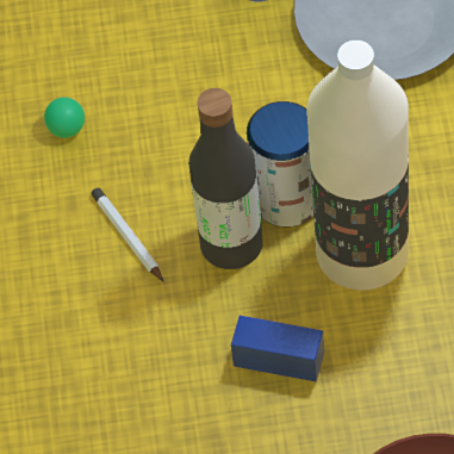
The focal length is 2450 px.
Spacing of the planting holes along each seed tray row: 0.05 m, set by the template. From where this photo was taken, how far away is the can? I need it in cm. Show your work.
True size ~ 5.0 cm
Edges: (255, 166), (309, 162)
Size in the image = sqrt((309 - 255)**2 + (166 - 162)**2) = 54 px
Depth = focal length * true size / size in the image = 2450 * 5.0 / 54 = 226.9 cm
